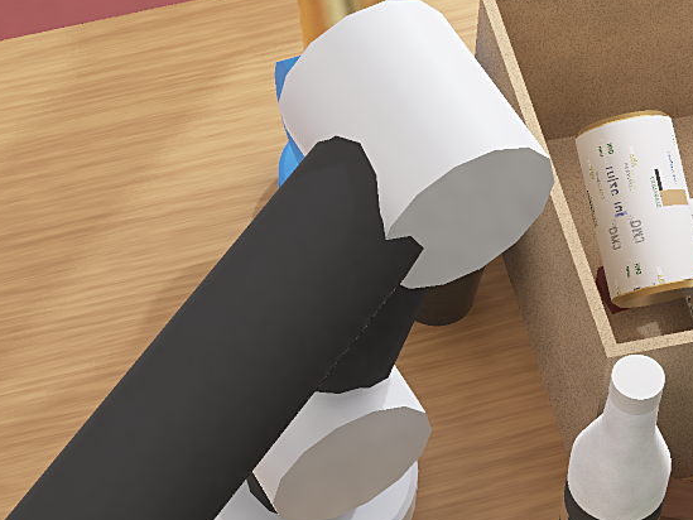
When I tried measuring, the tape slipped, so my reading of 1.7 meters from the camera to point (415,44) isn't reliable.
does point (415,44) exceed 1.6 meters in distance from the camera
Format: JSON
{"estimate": false}
